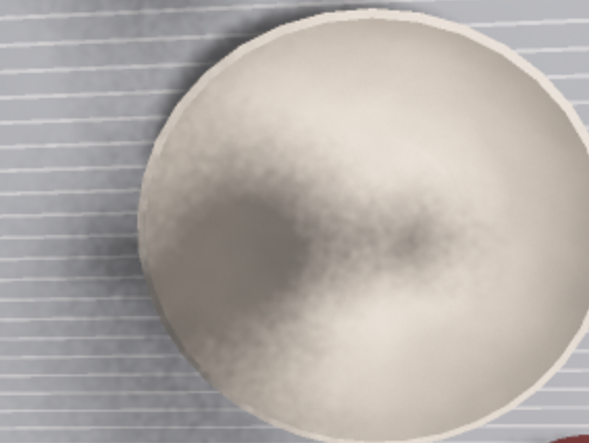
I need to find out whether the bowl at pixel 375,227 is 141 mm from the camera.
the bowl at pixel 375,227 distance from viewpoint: 290 mm
